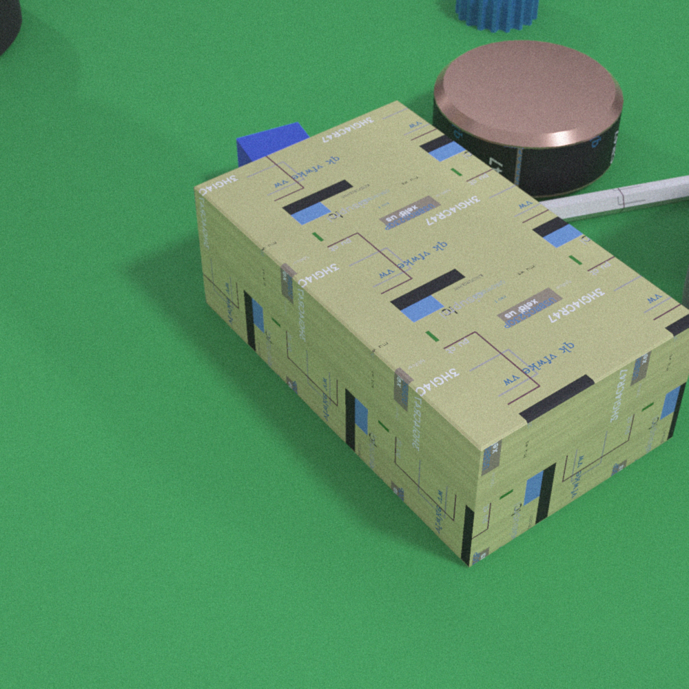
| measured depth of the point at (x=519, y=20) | 67.4 cm |
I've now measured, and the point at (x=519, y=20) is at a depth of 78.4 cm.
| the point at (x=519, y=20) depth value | 78.4 cm |
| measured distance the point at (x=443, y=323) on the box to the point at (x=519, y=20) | 35.2 cm |
